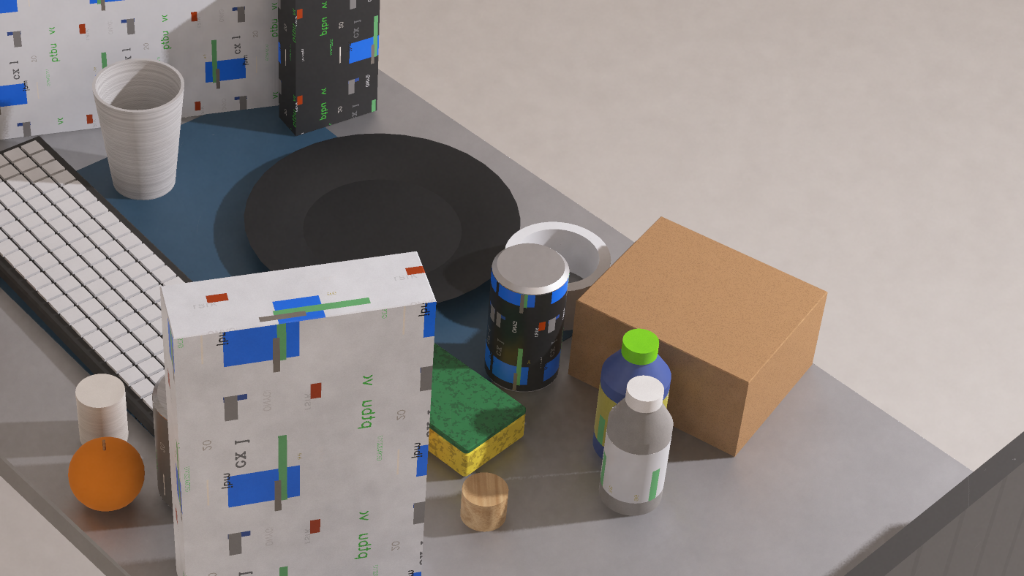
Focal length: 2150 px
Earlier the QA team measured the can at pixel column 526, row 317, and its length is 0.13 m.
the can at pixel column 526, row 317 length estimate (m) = 0.13
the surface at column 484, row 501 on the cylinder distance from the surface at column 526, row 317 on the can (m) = 0.17
